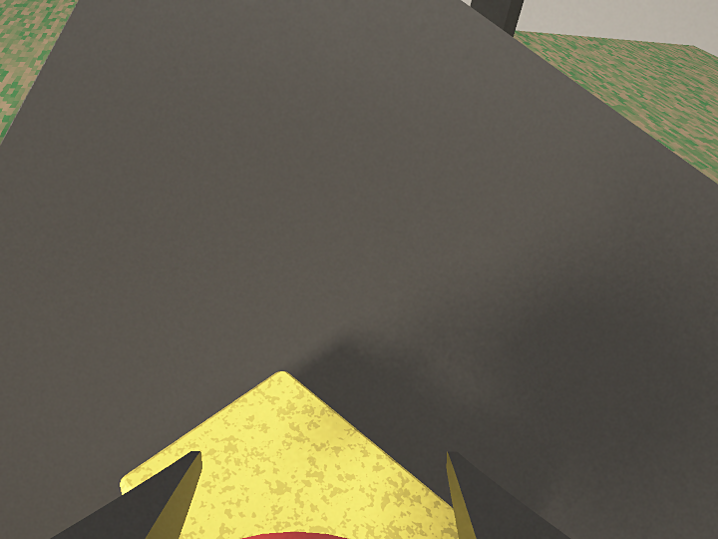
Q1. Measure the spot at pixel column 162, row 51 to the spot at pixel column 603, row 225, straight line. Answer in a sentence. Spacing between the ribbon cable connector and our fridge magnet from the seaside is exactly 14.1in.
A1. A string stretched from the spot at pixel column 162, row 51 to the spot at pixel column 603, row 225 would measure 17.2in.

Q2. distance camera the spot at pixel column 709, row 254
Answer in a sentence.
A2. Seen from the camera, the spot at pixel column 709, row 254 lies at a depth of 15.3in.

